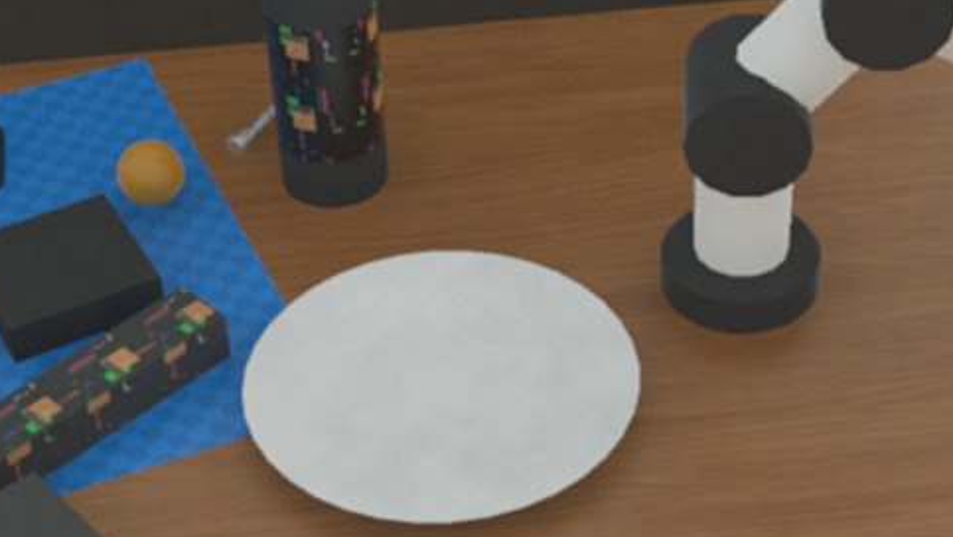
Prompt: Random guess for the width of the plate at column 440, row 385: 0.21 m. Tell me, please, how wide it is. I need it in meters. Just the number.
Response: 0.25

